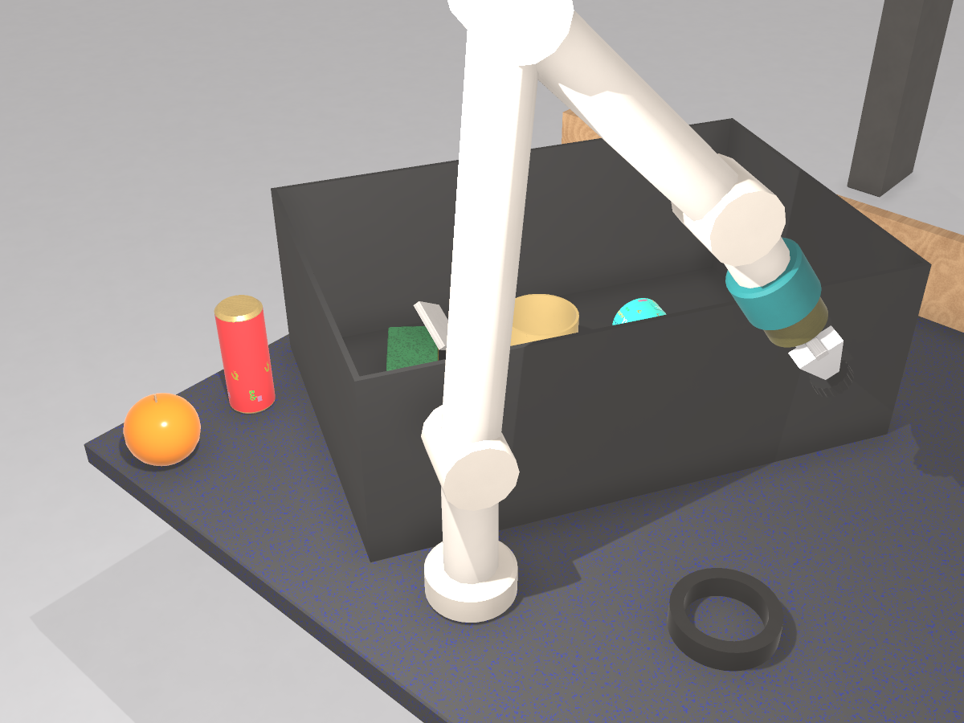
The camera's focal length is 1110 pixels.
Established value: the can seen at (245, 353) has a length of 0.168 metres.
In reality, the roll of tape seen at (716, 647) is 0.12 metres wide.
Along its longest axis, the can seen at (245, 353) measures 0.168 metres.
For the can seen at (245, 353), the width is 0.063 metres.
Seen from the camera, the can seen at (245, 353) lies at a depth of 1.492 metres.
